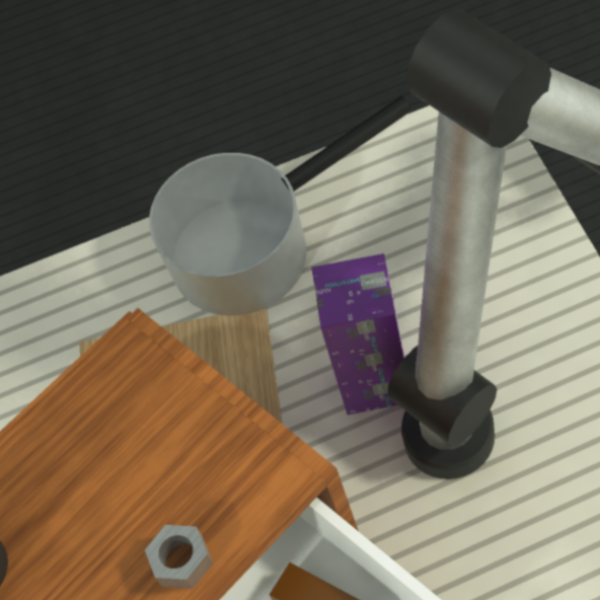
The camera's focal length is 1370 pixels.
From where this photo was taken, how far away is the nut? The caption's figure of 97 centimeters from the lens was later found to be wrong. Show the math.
Real span ≈ 3.9 cm
Edge pixels: (152, 567), (205, 546)
Span in the image = √((205 - 152)² + (567 - 546)²) = 57 px
Depth = focal length · real span / span in the image = 1370 · 3.9 / 57 = 93.7 cm
